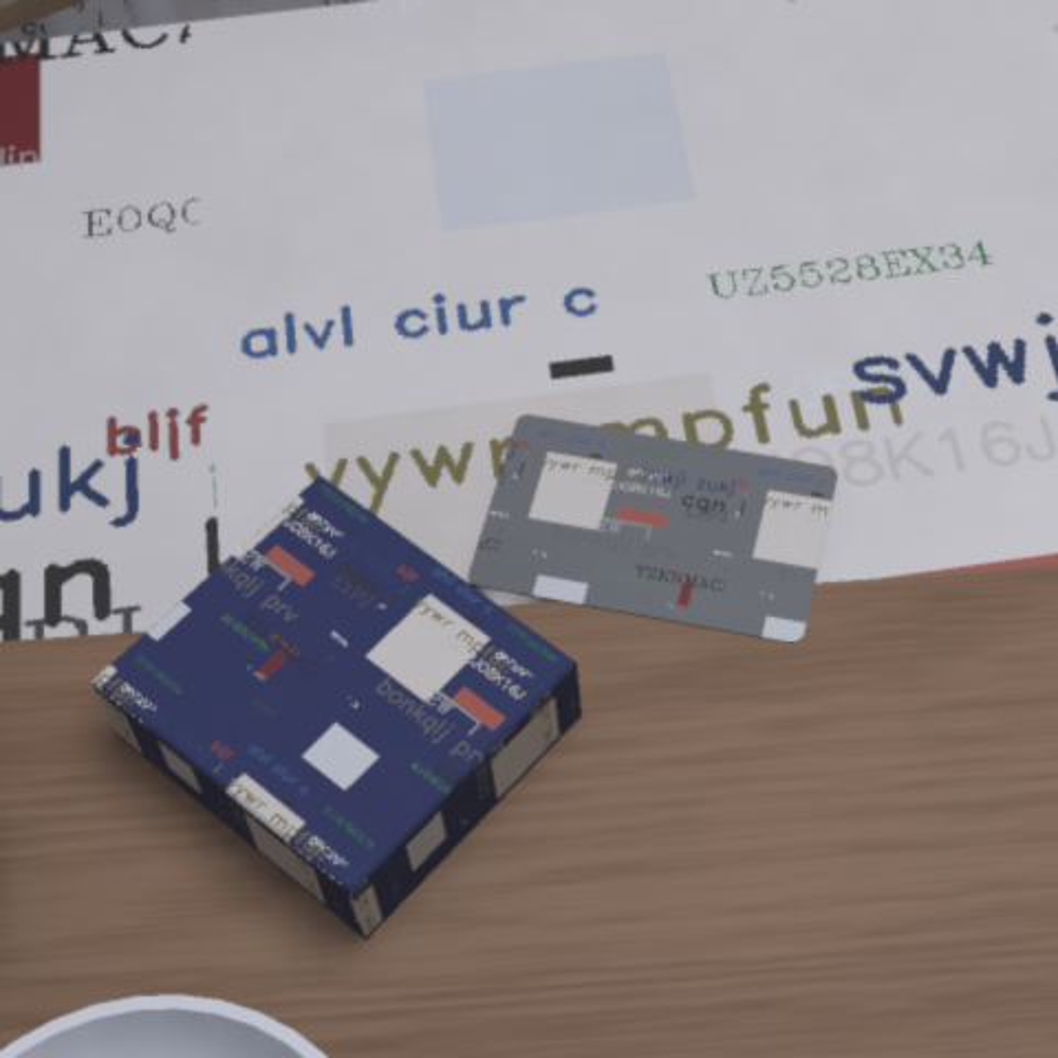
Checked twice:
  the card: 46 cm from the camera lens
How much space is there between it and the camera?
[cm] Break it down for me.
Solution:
Distance ≈ 46.0 cm (as stated)
So the depth is 46.0 cm.
